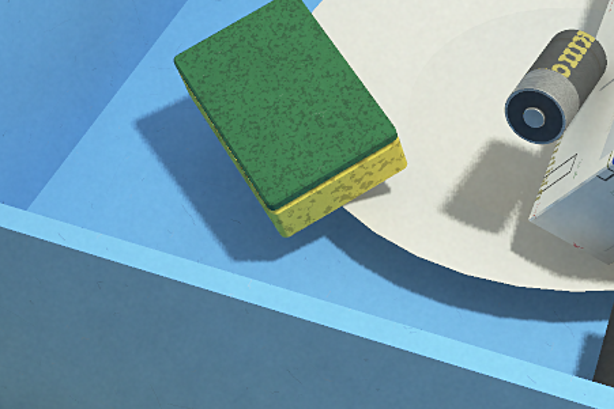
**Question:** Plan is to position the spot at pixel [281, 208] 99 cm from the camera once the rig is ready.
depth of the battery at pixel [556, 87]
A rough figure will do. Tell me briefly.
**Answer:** 74 cm, roughly.

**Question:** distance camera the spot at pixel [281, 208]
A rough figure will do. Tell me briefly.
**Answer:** Close to 78 cm.

